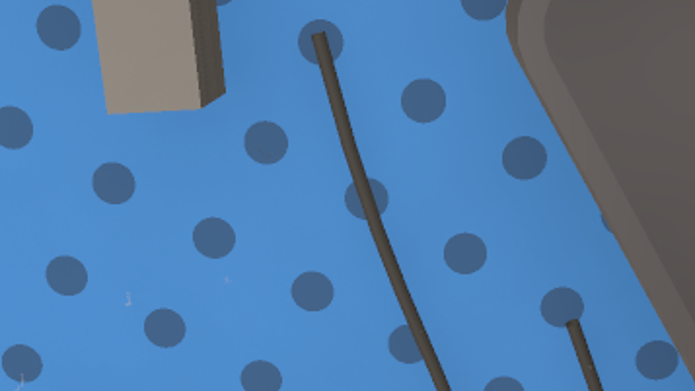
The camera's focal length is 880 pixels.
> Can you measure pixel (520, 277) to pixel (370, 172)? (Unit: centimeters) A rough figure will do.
~5 centimetres
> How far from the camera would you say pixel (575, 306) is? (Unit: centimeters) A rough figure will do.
Roughly 26 centimetres from the viewpoint.
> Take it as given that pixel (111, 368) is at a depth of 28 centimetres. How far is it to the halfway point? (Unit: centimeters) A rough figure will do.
That would be 14 centimetres.
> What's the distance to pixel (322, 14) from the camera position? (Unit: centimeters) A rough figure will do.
It's 25 centimetres away.
